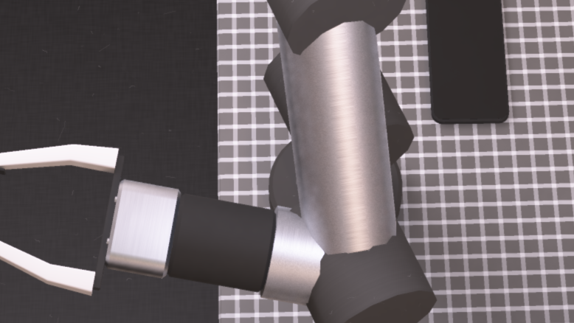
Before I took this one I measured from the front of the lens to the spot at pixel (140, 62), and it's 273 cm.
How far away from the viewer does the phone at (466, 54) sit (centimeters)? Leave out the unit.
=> 189
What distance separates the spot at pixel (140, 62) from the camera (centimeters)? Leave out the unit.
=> 273
